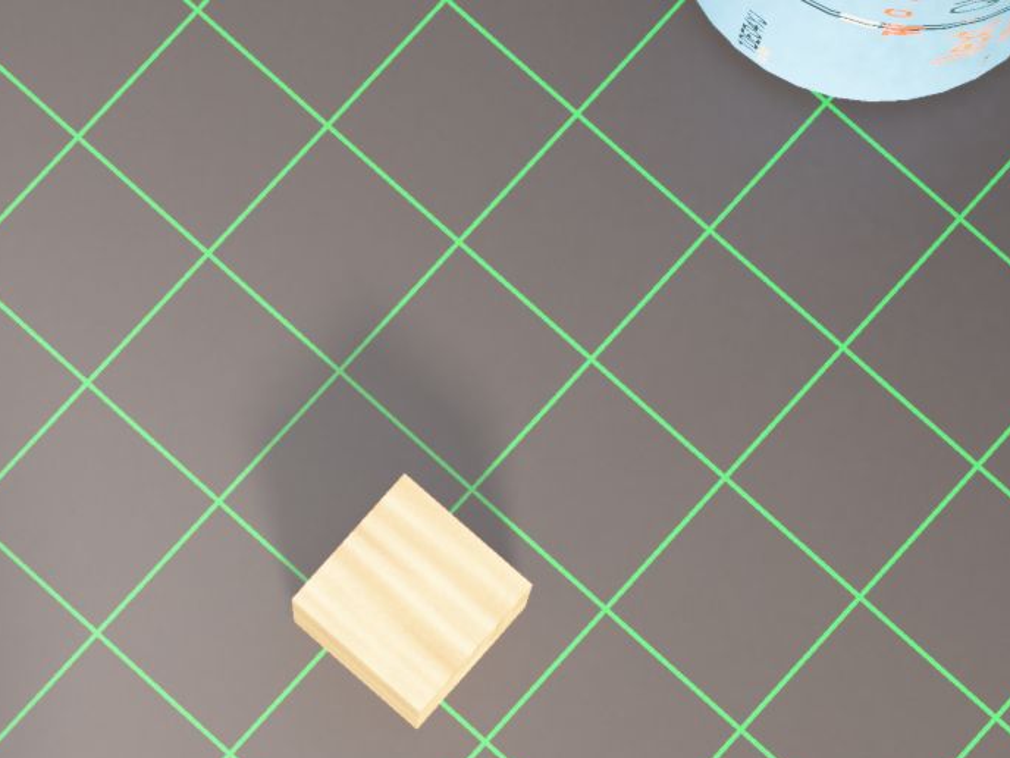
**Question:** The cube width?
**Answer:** 3.3 cm.

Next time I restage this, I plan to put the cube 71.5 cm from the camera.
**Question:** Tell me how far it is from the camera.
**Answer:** 75.2 cm.

